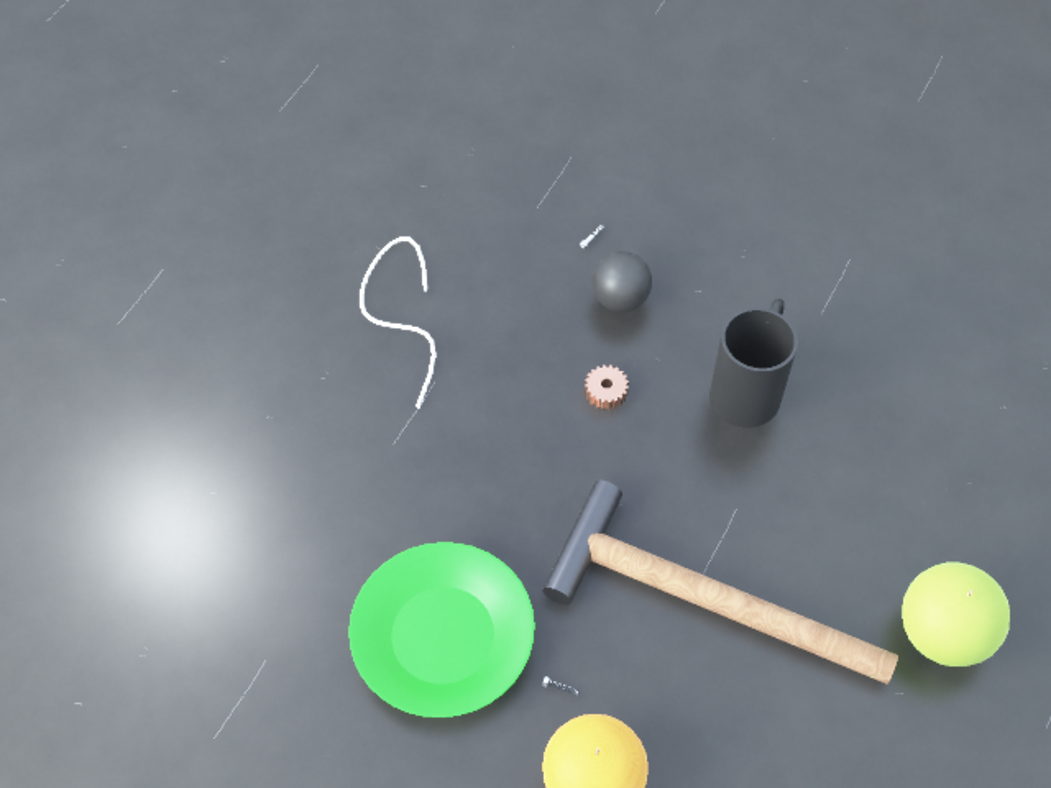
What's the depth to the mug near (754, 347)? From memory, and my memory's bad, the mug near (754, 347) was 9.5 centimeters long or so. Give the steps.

Actual size ≈ 11.1 cm
Edge pixels: (742, 426), (765, 309)
Size in the image = √((765 - 742)² + (426 - 309)²) = 119 px
Focal length ≈ 1400 px
Depth = focal length × actual size / size in the image = 1400 × 11.1 / 119 = 130.6 cm
